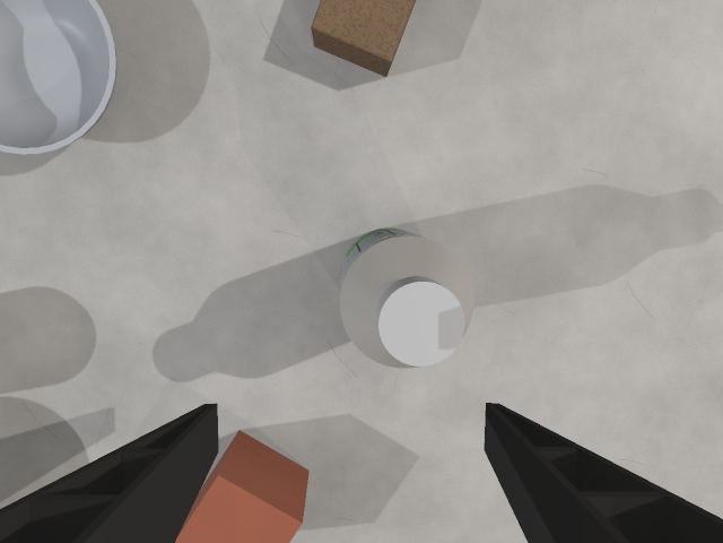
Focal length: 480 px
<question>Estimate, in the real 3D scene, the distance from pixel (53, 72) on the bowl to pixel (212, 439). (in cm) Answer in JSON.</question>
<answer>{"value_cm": 24.5}</answer>
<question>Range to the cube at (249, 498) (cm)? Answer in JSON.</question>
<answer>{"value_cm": 24.7}</answer>
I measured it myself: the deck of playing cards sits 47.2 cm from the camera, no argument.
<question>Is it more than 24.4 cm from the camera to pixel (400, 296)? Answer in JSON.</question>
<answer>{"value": false}</answer>
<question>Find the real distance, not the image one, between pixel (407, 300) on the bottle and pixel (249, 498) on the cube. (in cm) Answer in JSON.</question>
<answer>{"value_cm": 15.4}</answer>
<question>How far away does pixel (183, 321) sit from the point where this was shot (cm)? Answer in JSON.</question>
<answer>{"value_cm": 28.5}</answer>
